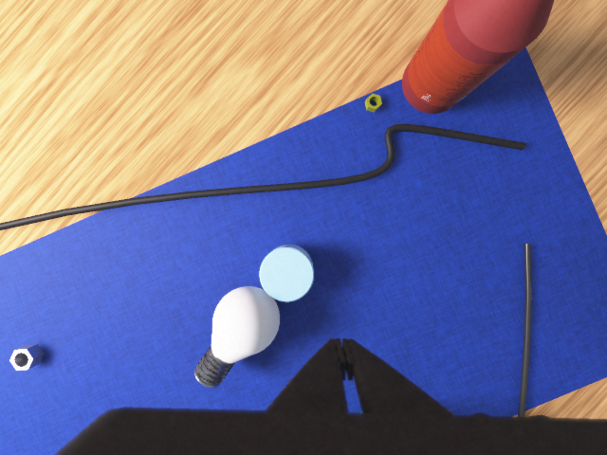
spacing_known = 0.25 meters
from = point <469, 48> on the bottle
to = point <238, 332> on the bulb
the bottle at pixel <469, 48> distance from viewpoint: 0.165 meters
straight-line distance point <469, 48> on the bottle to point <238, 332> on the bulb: 0.25 meters
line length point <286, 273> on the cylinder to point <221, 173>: 0.117 meters
